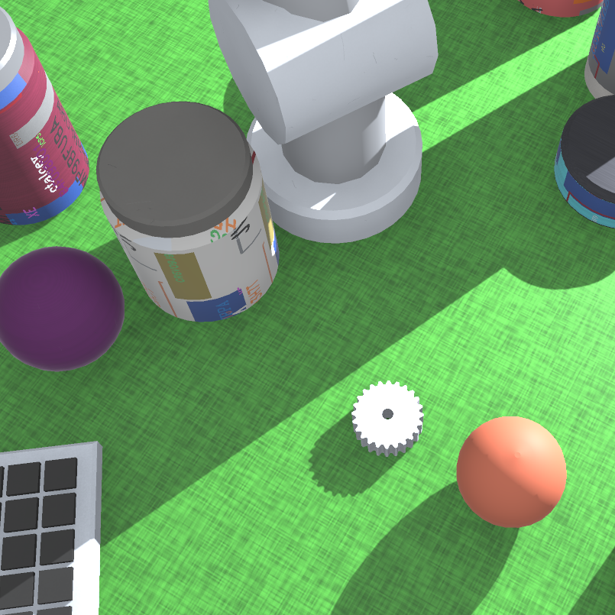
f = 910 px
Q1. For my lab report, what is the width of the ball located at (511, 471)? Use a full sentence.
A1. For the ball located at (511, 471), the width is 5.5 centimetres.

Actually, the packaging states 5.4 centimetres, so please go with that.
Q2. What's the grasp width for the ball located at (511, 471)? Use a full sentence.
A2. The true width of the ball located at (511, 471) is 5.4 centimetres.

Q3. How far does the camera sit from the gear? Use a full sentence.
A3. The camera sees the gear at a depth of 48.9 centimetres.

